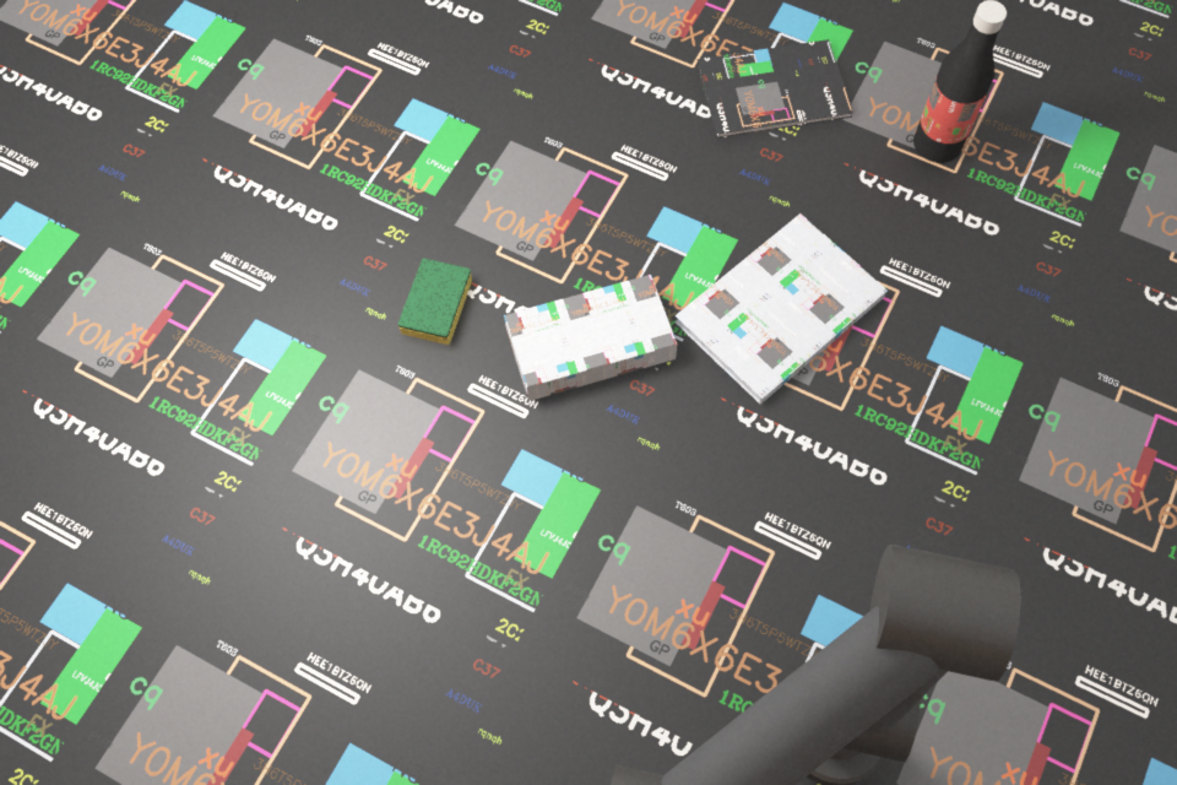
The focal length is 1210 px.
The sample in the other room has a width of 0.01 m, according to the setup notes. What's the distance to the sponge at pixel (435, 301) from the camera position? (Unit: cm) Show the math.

Real size ≈ 6.2 cm
Opposite edges: (410, 292), (459, 310)
Apparent size = √((459 - 410)² + (310 - 292)²) = 52 px
Depth = focal length × real size / apparent size = 1210 × 6.2 / 52 = 144.3 cm
